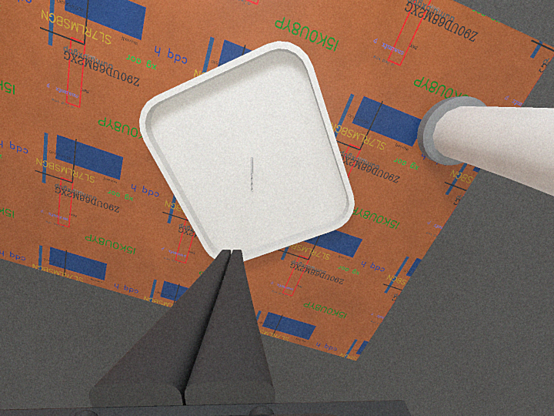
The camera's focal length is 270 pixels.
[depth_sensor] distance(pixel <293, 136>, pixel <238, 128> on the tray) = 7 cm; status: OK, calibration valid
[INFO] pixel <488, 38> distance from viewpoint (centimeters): 30
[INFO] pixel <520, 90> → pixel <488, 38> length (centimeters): 7
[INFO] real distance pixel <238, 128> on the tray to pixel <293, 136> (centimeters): 7
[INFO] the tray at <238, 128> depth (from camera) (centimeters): 33
